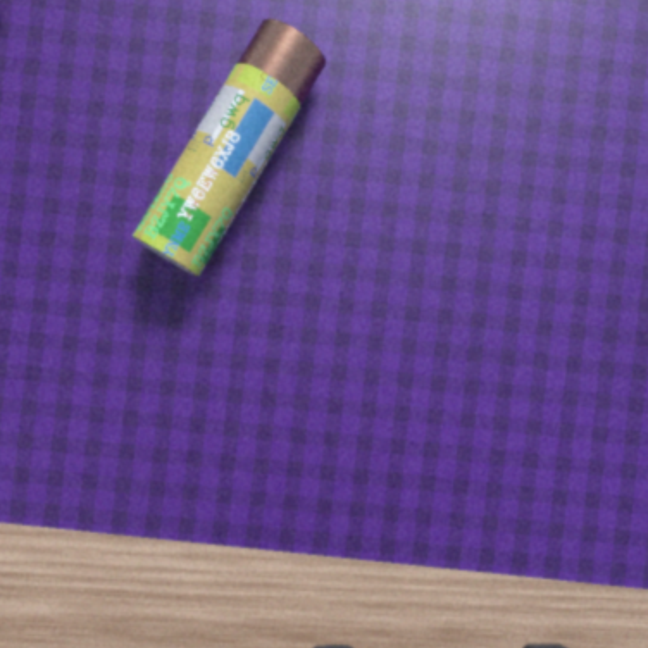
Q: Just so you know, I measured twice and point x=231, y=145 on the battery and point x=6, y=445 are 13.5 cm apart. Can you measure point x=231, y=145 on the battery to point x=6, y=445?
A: 13.5 cm
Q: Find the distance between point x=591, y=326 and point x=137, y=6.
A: 20.4 cm
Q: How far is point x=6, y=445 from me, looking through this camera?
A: 30 cm
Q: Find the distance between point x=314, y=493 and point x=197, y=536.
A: 4.6 cm
